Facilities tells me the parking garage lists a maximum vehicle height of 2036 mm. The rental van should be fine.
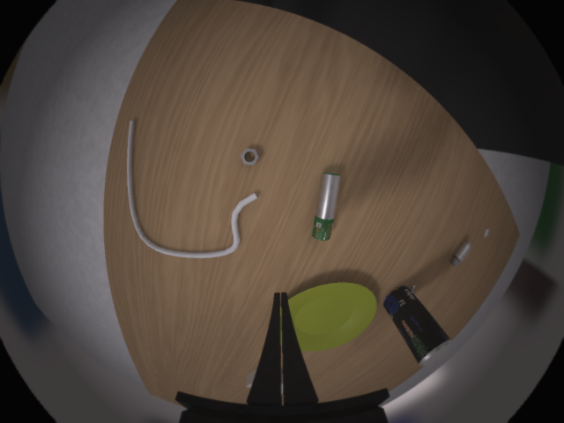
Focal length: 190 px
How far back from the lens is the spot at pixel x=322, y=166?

197 mm.

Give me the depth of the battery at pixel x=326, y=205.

188 mm.

